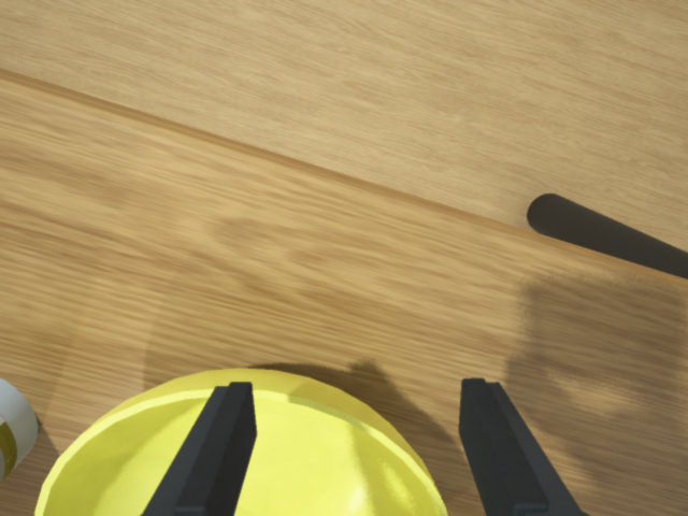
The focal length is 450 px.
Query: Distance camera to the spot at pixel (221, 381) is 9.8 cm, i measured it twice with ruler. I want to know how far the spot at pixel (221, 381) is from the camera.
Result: Depth: 9.8 cm.
